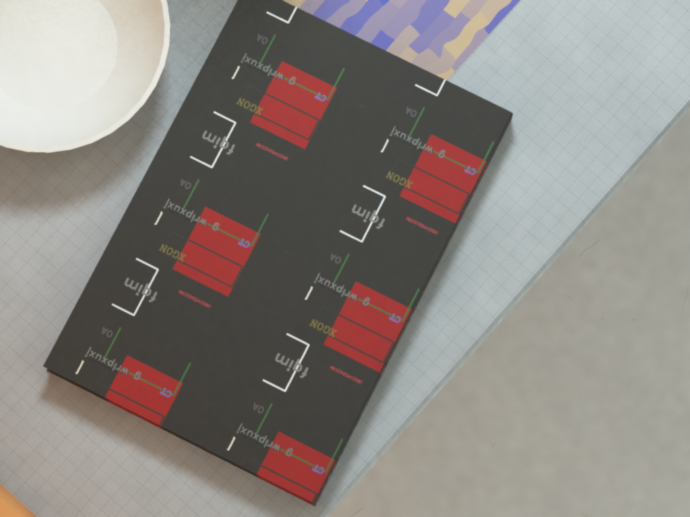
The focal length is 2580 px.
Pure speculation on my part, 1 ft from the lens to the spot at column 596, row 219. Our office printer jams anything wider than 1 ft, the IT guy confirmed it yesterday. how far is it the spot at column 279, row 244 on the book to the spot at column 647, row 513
3.2 ft
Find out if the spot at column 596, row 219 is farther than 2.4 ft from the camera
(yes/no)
yes
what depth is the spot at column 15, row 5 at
4.9 ft
